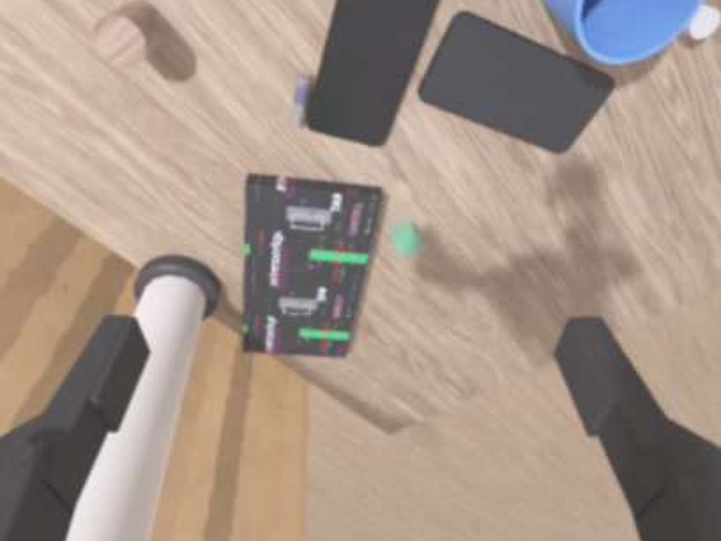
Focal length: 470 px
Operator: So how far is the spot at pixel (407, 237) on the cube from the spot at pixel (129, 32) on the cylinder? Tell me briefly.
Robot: About 0.289 meters, straight-line.
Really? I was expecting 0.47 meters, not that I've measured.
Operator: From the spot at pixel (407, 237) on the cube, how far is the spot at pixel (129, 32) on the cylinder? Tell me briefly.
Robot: That's roughly 0.289 meters.
